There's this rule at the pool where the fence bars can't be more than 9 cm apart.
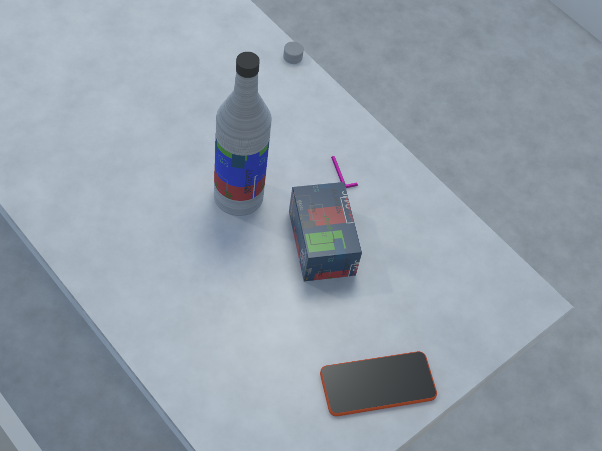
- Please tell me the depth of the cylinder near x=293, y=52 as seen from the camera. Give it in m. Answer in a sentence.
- It's 1.68 m away.
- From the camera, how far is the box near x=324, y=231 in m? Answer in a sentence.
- That's 1.44 m.
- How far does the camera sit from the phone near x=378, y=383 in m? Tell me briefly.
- 1.38 m or so.
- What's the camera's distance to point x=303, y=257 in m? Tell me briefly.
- Close to 1.45 m.
